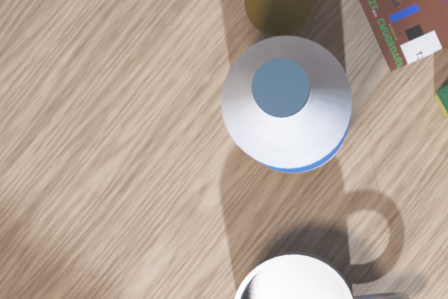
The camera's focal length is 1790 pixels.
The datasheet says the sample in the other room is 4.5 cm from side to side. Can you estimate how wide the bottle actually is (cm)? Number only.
7.9
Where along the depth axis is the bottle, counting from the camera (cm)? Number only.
91.9
